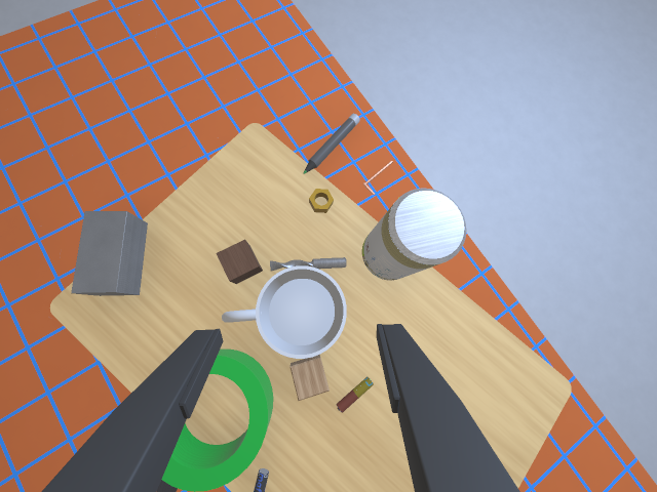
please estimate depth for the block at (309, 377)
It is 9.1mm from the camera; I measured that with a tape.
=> That 9.1mm doesn't fit this picture. I'd estimate 295mm.
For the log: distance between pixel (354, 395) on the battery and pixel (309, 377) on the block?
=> 54mm.
